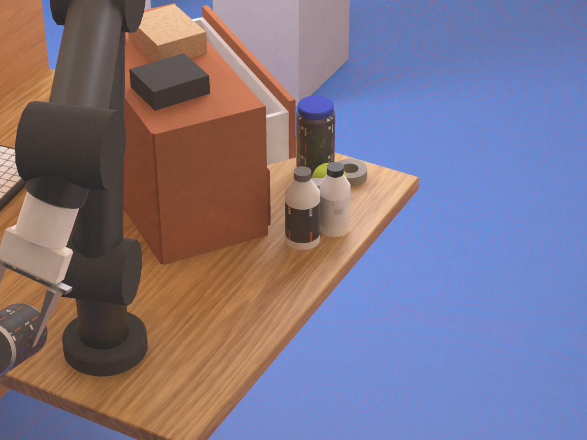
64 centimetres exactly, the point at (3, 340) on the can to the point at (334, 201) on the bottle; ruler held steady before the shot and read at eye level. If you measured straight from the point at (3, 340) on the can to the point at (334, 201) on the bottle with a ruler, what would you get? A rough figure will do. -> 64 centimetres.
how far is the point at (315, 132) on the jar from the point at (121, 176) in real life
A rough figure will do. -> About 44 centimetres.
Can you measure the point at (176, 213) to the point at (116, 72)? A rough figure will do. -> About 32 centimetres.
